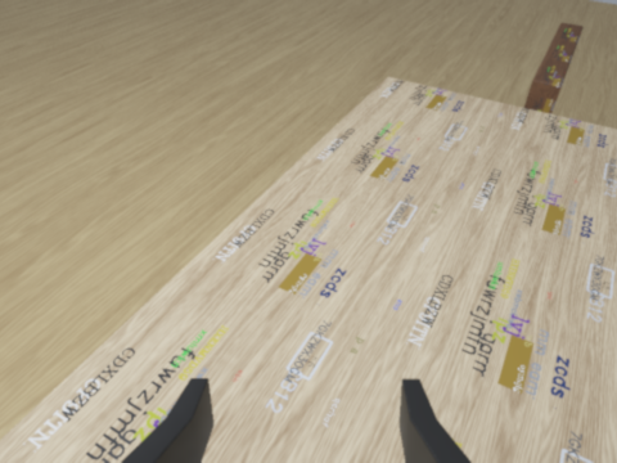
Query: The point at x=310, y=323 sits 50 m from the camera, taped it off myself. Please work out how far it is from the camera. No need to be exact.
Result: That 50 m doesn't fit this picture. I'd estimate 50 cm.
